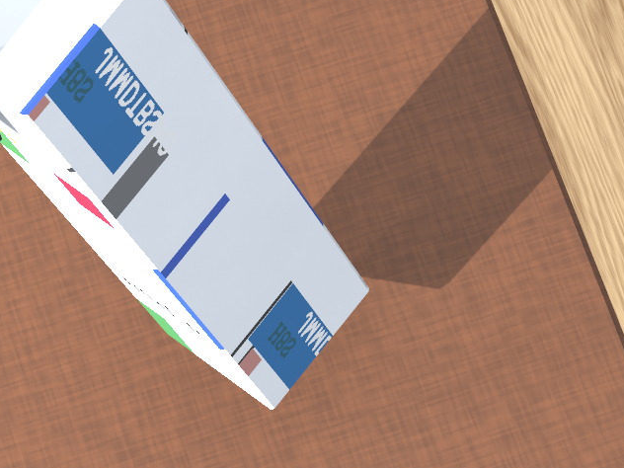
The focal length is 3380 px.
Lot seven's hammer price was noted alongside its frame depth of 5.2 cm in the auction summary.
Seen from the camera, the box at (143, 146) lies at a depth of 77.1 cm.
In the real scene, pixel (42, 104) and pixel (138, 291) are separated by 14.5 cm, point to point.
